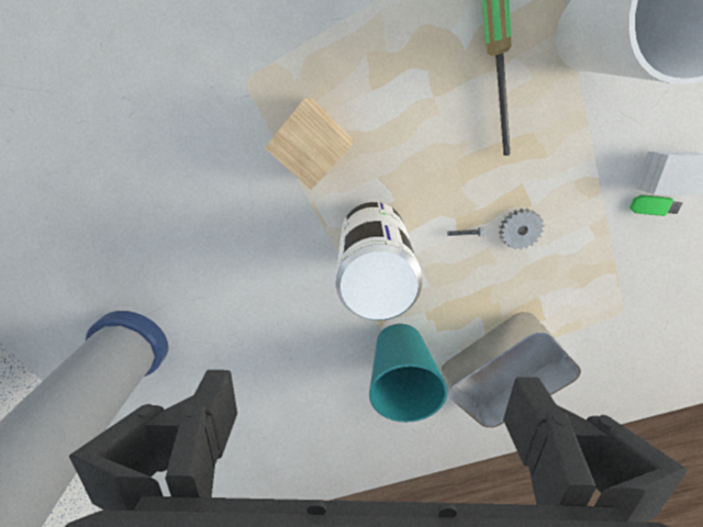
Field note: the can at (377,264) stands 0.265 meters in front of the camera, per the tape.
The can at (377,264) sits 0.265 meters from the camera.
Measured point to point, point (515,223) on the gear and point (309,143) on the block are 0.229 meters apart.
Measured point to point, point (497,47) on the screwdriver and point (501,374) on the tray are 0.379 meters apart.
